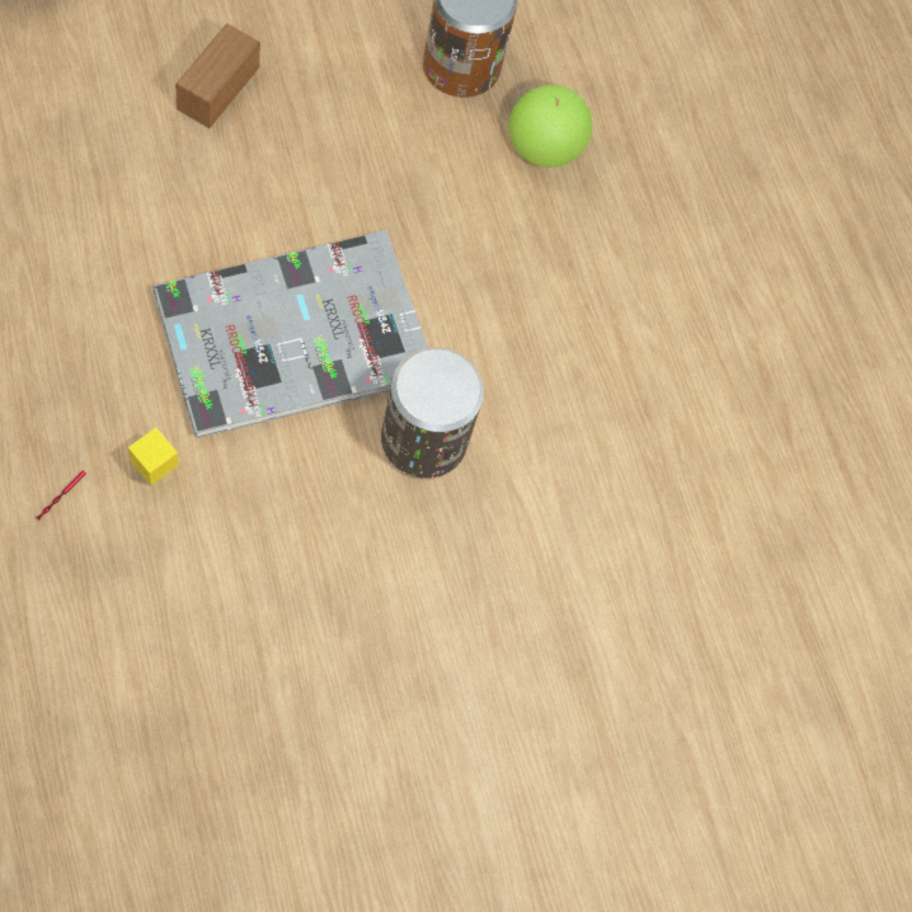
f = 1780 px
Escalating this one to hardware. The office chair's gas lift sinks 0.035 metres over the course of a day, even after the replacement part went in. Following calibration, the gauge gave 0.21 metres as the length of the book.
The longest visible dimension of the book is 0.21 metres.
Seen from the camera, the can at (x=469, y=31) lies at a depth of 1.54 metres.
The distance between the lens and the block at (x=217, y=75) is 1.6 metres.
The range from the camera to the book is 1.52 metres.
